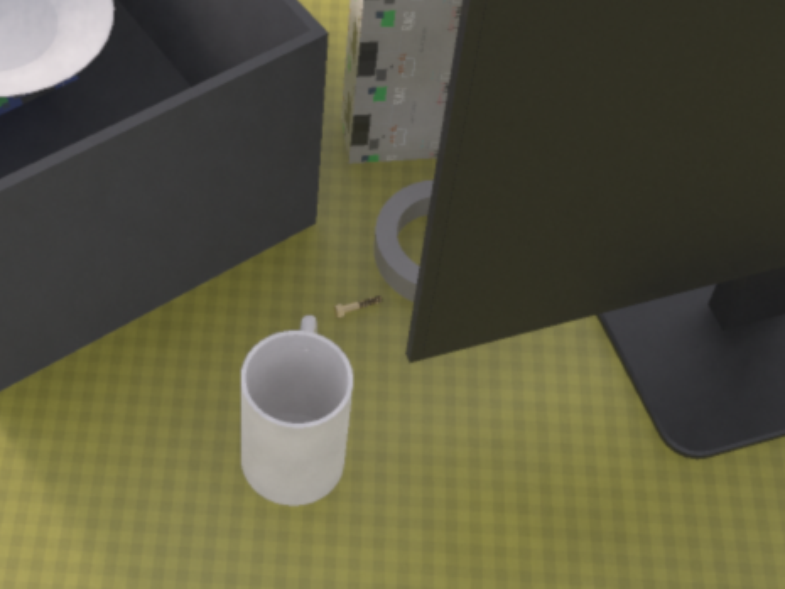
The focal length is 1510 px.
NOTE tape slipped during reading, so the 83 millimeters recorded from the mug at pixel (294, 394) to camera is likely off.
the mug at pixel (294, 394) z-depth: 1078 millimeters.
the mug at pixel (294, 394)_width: 70 millimeters.
